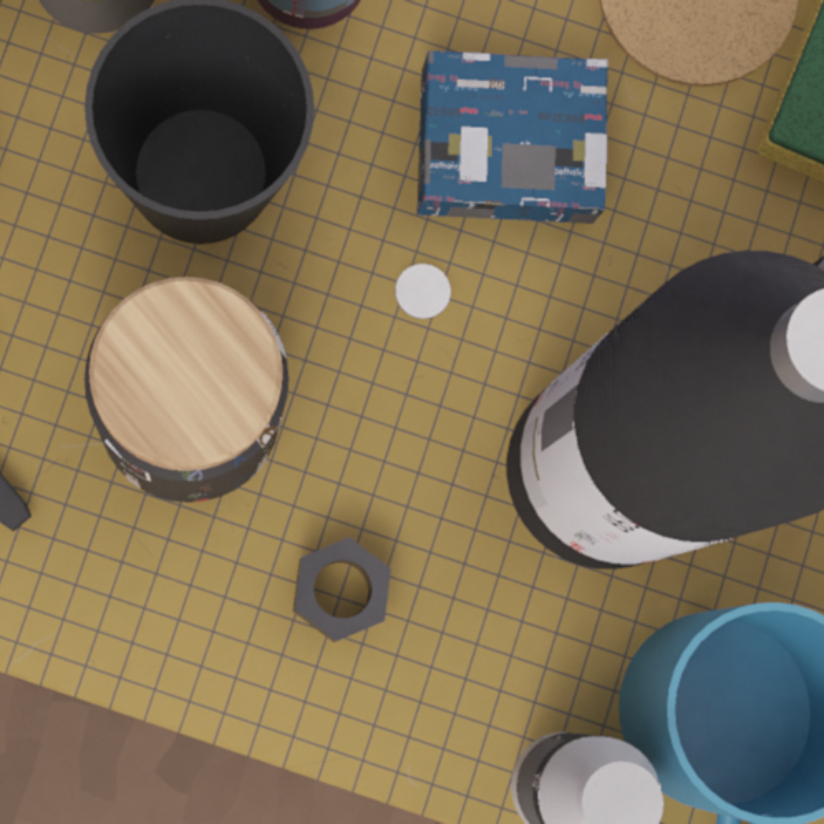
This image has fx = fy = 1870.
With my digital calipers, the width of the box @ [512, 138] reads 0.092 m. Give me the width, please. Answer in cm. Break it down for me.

True size = 9.2 cm (from the question)
Answer: 9.2 cm
